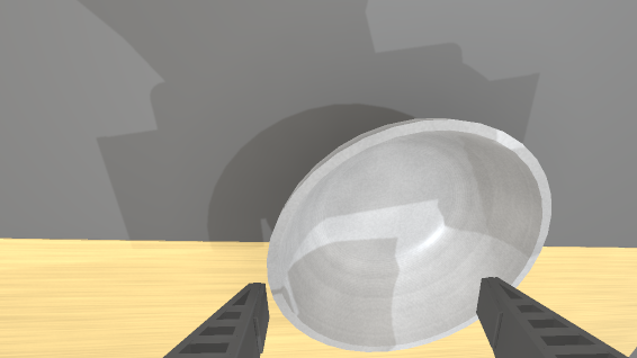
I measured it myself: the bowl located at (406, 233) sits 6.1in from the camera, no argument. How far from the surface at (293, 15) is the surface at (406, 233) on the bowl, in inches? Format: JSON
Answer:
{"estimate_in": 3.5}
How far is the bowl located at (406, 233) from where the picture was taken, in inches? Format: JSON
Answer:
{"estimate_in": 6.1}
